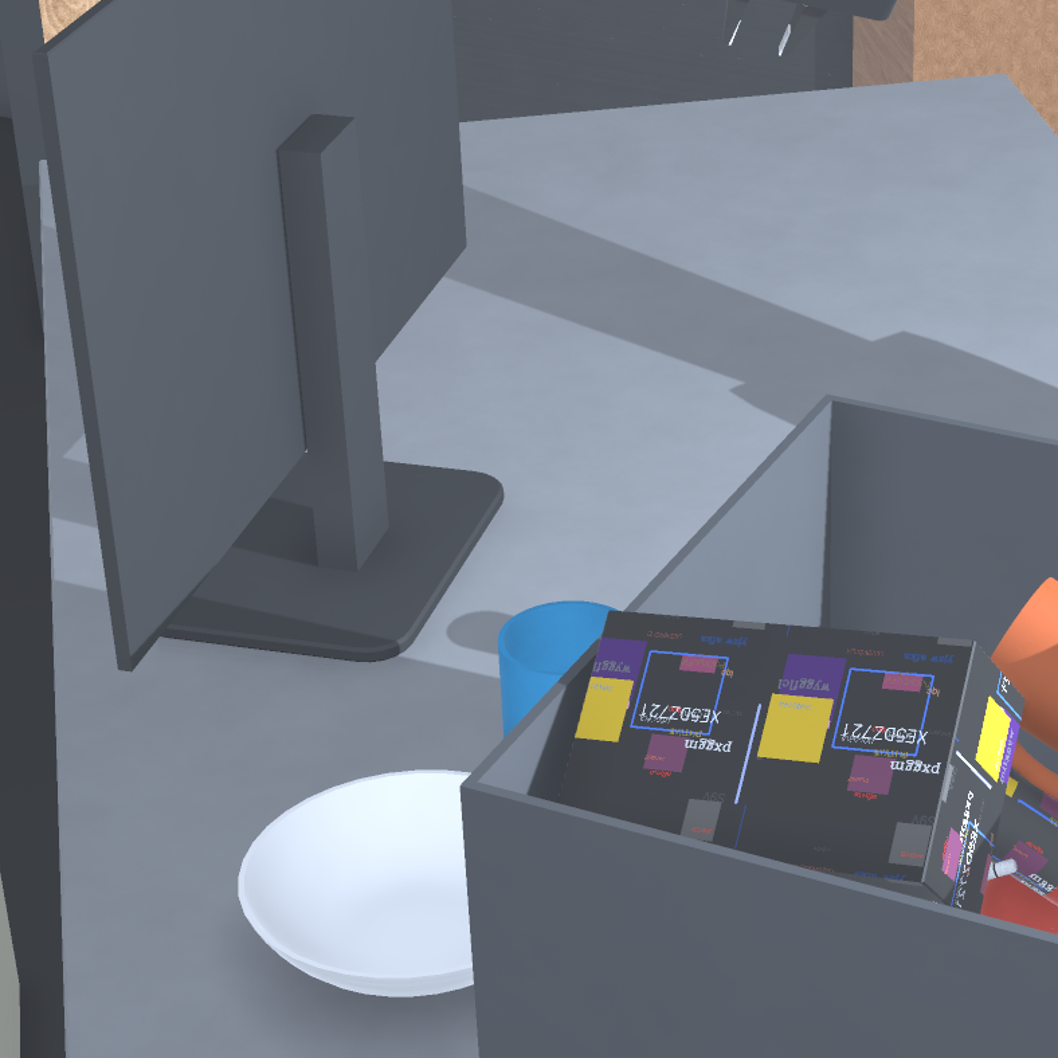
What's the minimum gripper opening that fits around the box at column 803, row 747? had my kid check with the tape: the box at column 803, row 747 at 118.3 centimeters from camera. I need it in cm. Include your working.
Distance = 118.3 cm (your figure)
Edges: (768, 858), (828, 628)
Apparent span = √((828 − 768)² + (858 − 628)²) = 238 px
Focal length ≈ 2880 px
True span = distance × apparent span / focal length = 118.3 × 238 / 2880 = 9.8 cm
